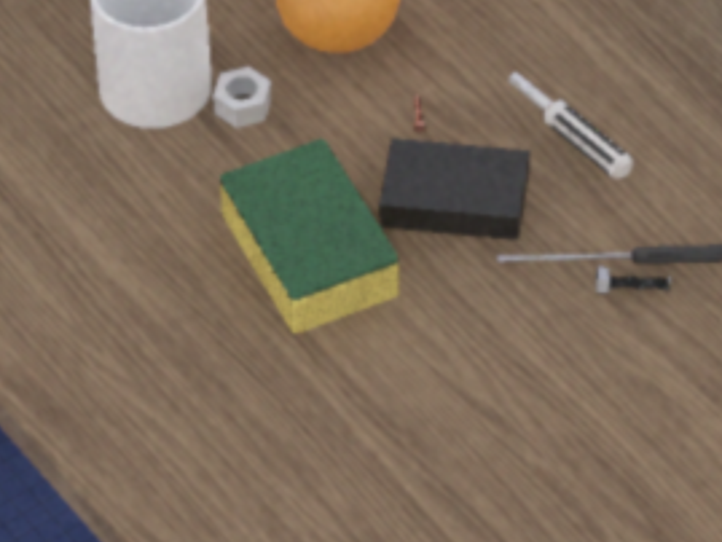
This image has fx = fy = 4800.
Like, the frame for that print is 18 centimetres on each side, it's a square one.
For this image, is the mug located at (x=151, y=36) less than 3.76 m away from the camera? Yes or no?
Yes
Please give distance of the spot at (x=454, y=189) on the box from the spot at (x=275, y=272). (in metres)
0.13
